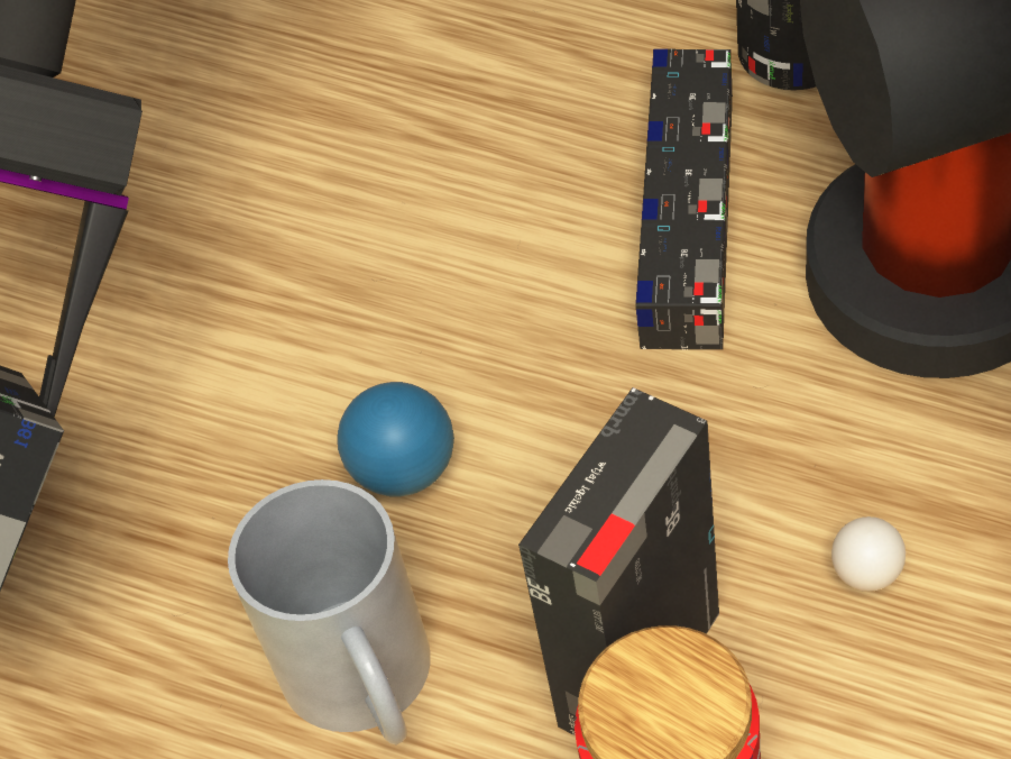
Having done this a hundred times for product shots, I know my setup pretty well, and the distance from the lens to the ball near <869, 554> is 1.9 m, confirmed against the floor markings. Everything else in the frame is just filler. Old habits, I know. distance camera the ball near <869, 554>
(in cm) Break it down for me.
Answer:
Distance from the camera ≈ 190.0 cm, as given
There's nothing to calculate: the depth is 190.0 cm.
